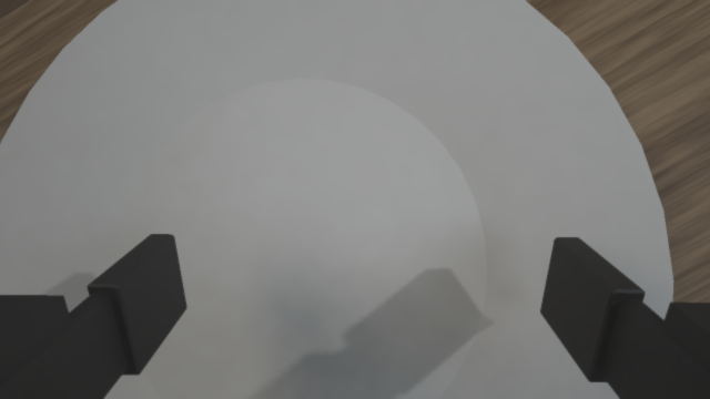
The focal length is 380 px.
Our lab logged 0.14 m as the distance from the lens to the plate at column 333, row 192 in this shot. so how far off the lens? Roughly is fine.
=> 0.14 m
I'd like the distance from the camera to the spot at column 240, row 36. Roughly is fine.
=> 0.15 m
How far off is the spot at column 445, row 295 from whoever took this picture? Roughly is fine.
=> 0.13 m
